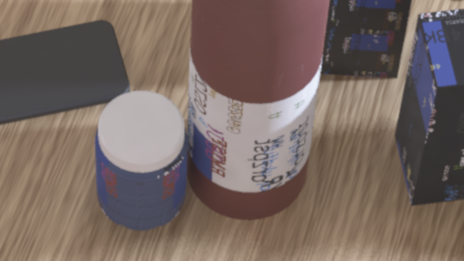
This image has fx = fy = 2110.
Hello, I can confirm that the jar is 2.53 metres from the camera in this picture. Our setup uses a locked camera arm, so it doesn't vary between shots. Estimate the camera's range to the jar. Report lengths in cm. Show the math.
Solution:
Distance: about 253.0 cm (from the question)
Answer: 253.0 cm
